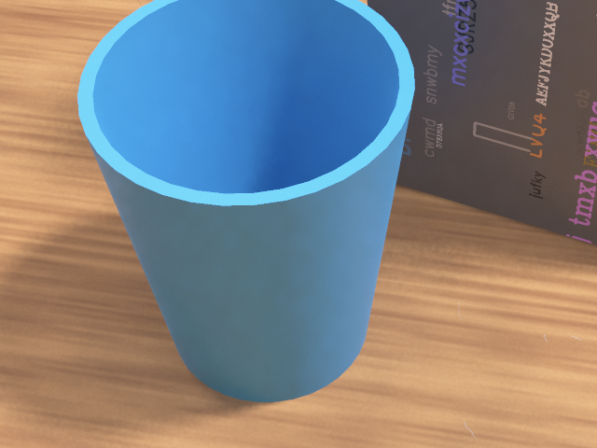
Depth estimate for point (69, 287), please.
Roughly 33.5 cm from the viewpoint.
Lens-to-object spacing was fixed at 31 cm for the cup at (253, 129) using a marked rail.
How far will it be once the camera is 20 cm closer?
That would be 11 cm.
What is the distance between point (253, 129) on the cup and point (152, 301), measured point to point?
I get 5.1 cm.
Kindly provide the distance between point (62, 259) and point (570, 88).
13.1 cm
